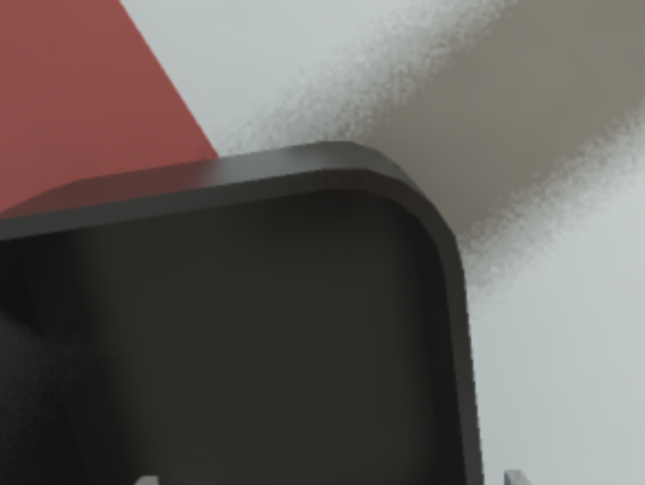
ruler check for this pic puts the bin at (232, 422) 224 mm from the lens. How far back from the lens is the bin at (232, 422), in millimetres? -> 224 mm.
